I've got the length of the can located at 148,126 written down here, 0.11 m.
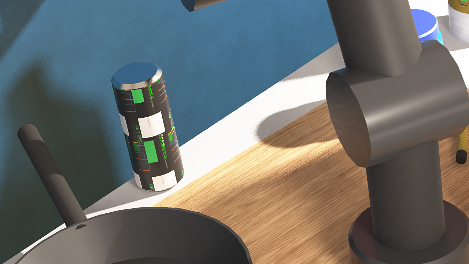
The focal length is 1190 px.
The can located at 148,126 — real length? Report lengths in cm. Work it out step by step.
Real size ≈ 11.0 cm (from the question)
So the length is 11.0 cm.
